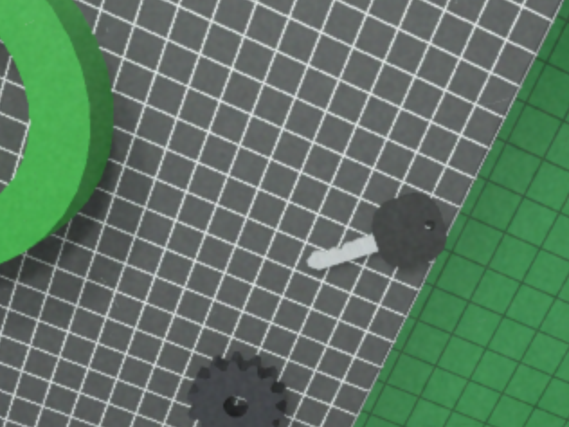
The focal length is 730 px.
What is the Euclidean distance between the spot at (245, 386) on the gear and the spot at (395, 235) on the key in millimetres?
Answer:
83 mm
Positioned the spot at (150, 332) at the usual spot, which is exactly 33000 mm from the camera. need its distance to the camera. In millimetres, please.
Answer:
I think there's been a mix-up: it looks like 293 mm, not 33000 mm.
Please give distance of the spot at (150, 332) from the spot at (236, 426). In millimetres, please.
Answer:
50 mm
